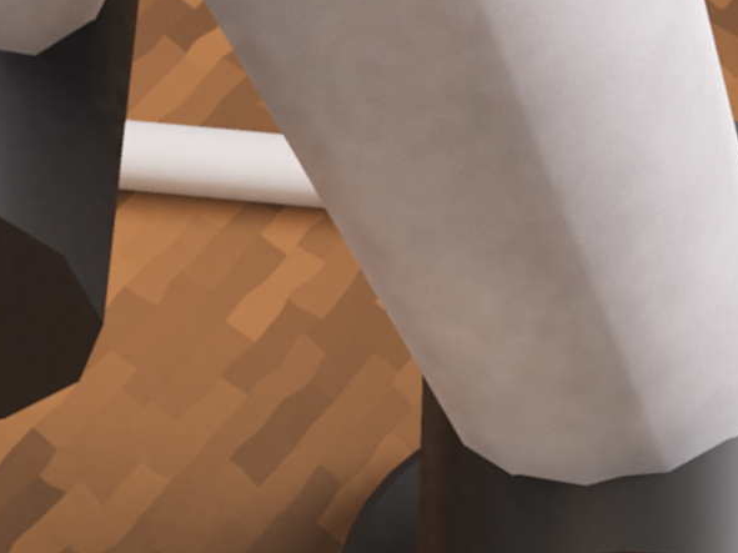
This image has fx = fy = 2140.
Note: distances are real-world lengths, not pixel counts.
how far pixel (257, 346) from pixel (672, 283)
13.8 in
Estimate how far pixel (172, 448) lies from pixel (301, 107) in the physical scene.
15.3 in
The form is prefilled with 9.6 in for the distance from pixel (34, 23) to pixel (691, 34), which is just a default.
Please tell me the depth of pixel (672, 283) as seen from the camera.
16.6 in
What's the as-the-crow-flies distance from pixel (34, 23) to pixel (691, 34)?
4.8 in
